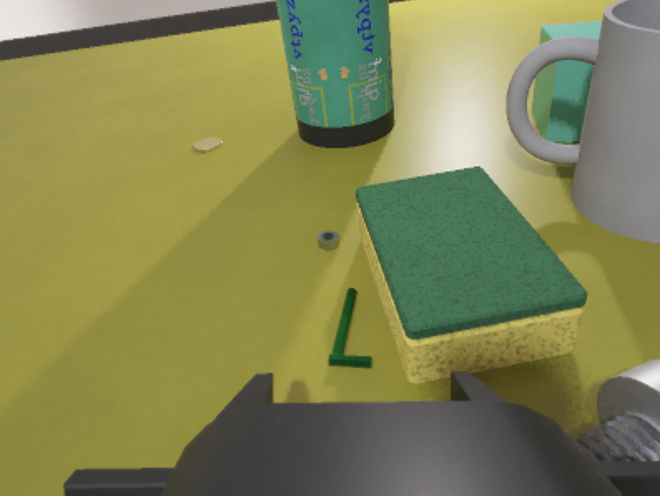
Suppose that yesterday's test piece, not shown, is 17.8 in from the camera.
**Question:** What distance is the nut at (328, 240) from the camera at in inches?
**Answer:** 9.7 in

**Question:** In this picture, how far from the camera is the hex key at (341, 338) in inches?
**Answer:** 7.7 in

